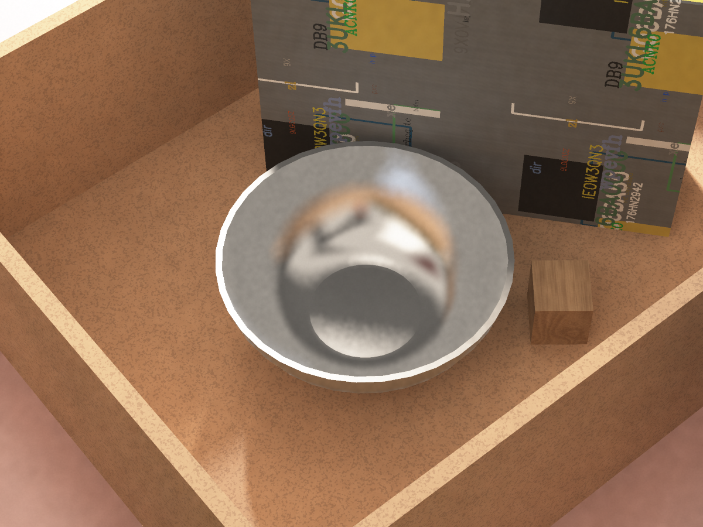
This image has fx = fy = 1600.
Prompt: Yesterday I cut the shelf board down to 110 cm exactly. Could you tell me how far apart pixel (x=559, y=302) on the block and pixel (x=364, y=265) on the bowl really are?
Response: 10 cm

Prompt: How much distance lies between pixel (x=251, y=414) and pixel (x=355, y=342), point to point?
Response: 6 cm

